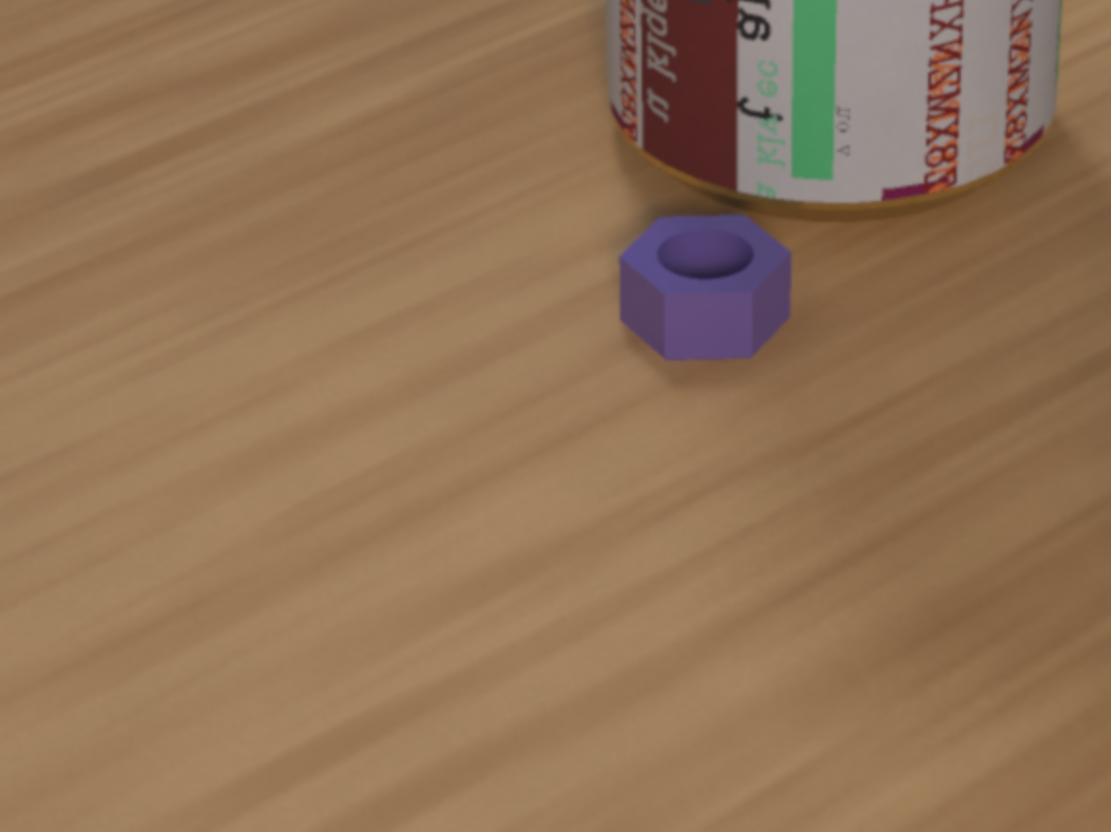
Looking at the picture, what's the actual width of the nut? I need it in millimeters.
approximately 18 millimetres

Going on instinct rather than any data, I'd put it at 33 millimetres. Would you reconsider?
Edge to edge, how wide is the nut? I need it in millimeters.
approximately 18 millimetres

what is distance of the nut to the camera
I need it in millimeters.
approximately 366 millimetres

